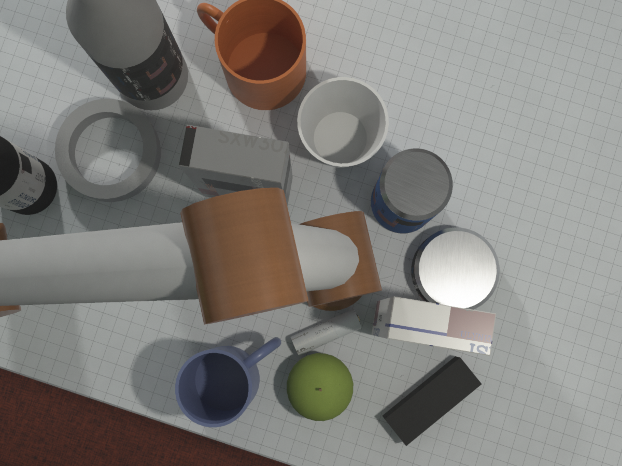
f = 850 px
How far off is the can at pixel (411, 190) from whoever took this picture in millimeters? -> around 761 mm
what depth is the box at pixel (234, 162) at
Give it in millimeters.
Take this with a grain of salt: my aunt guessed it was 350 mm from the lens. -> around 707 mm
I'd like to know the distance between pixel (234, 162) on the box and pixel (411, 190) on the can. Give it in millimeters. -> around 164 mm
